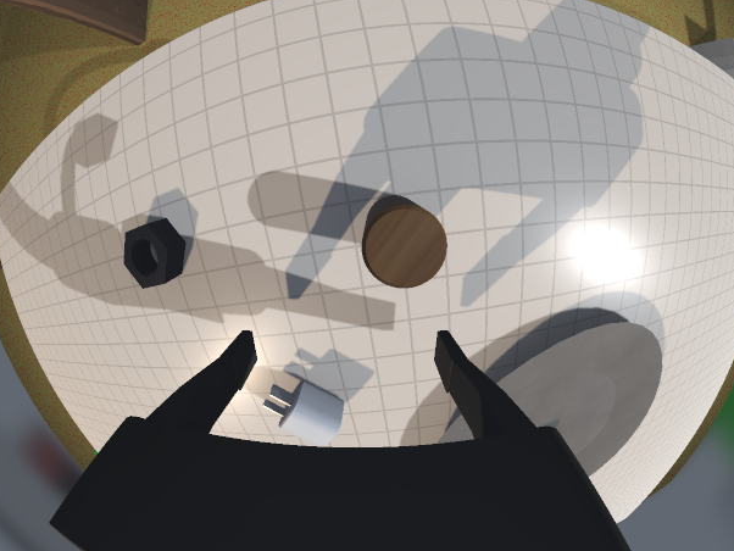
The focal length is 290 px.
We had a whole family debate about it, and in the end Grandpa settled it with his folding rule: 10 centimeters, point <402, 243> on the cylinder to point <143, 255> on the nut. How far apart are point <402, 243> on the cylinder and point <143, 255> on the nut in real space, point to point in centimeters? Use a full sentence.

From point <402, 243> on the cylinder to point <143, 255> on the nut it is 10 centimeters.

